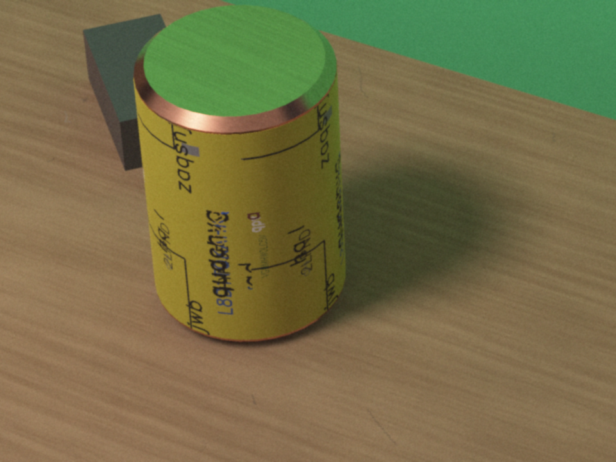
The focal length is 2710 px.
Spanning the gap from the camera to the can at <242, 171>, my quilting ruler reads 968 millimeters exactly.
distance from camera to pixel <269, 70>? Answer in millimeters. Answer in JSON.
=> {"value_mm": 975}
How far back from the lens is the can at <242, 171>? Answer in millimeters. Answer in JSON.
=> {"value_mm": 968}
